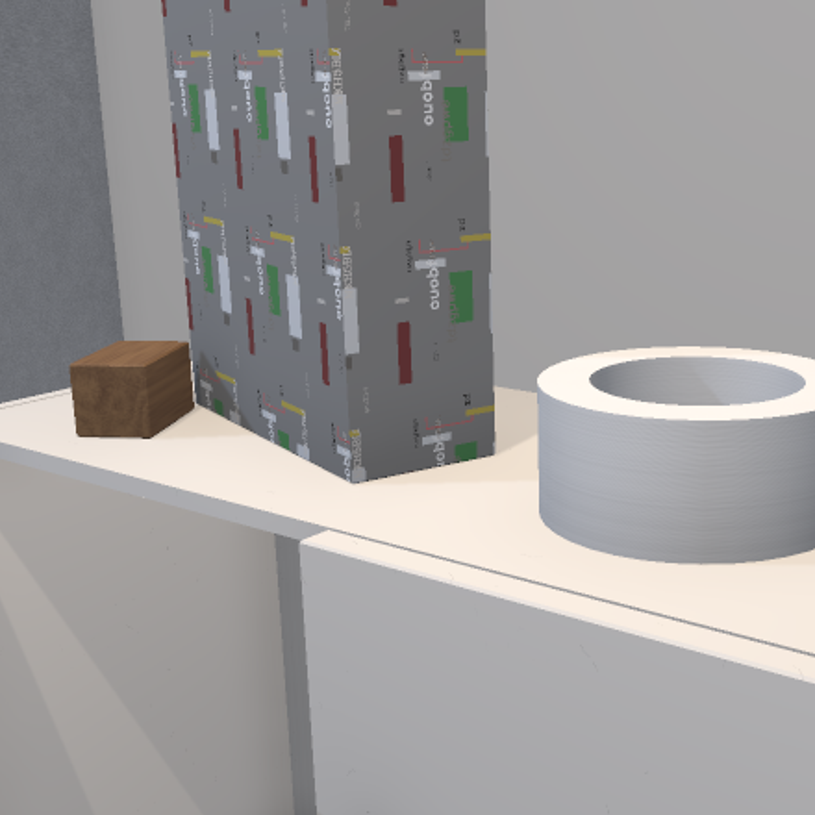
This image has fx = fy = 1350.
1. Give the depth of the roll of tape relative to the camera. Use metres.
About 0.426m.
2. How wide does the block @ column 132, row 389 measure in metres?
About 0.055m.
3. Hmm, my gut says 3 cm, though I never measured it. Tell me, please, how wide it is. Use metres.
About 0.055m.
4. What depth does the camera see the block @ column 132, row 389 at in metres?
About 0.578m.
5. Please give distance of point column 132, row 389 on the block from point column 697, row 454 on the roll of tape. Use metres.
About 0.275m.
